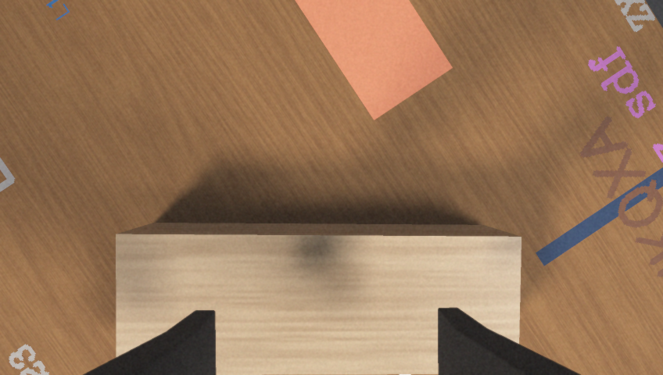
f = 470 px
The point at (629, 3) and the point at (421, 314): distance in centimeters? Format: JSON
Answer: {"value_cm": 16.8}
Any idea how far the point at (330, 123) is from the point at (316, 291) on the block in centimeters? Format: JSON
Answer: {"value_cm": 7.6}
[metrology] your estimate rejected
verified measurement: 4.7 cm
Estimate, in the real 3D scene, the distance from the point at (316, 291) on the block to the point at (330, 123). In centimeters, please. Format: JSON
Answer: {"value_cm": 4.7}
